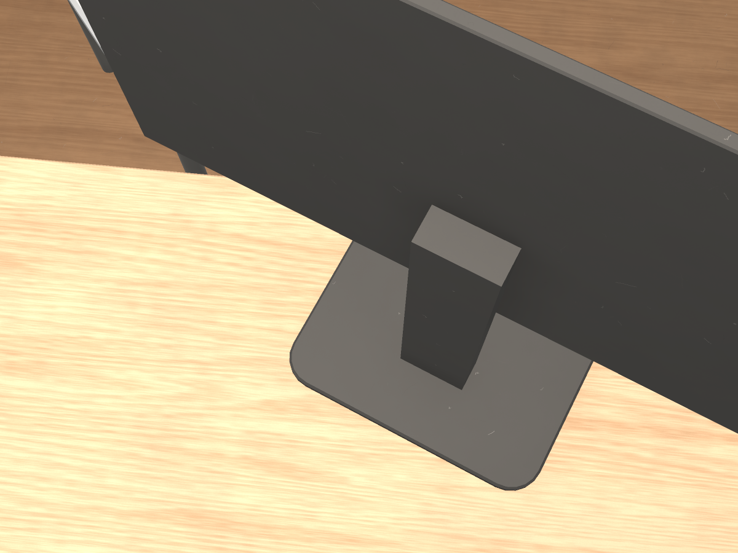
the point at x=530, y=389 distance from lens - 80.5 centimeters.
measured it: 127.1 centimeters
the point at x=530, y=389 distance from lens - 127.1 centimeters.
